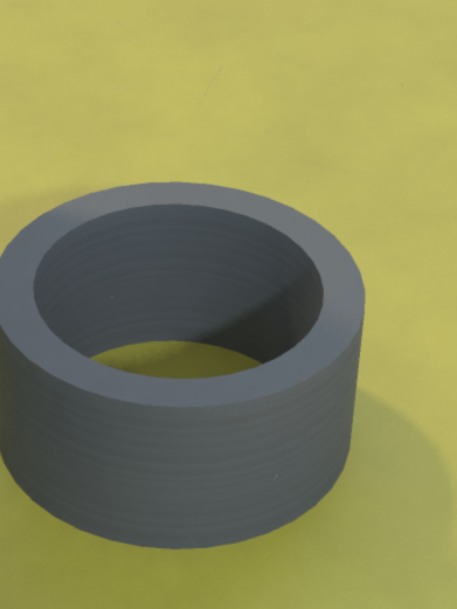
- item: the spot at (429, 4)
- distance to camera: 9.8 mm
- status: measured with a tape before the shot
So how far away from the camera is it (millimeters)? About 762 mm, going by the photo. Is 9.8 mm a typo?
